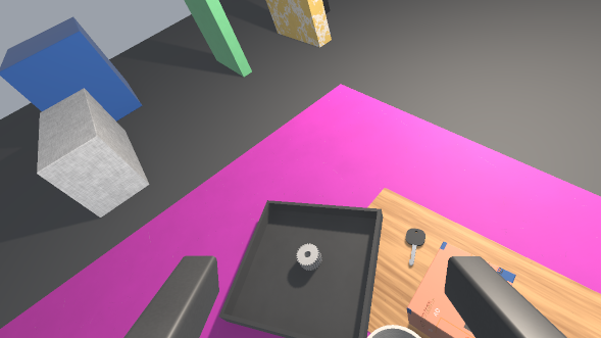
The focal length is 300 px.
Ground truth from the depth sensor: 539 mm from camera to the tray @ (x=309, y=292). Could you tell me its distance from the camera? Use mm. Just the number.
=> 539
